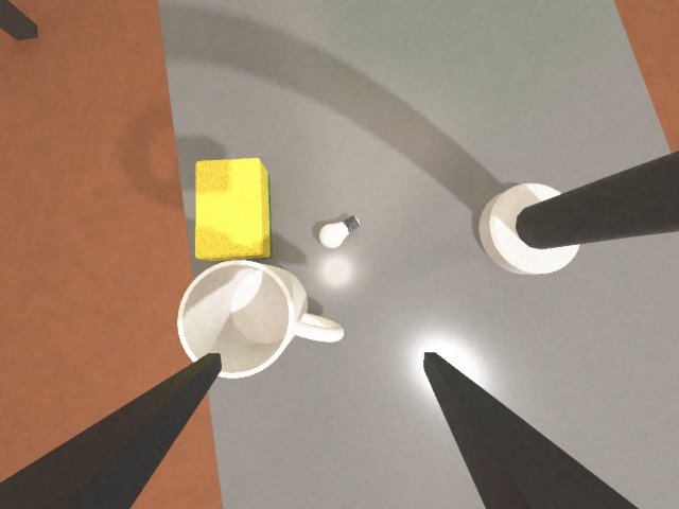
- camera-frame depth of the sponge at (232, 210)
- 20.6 centimetres
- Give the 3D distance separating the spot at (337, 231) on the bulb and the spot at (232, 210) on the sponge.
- 9.5 centimetres
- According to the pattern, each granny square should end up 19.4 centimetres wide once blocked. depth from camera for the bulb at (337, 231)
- 21.7 centimetres
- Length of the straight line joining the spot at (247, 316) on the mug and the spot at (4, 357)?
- 135.2 centimetres
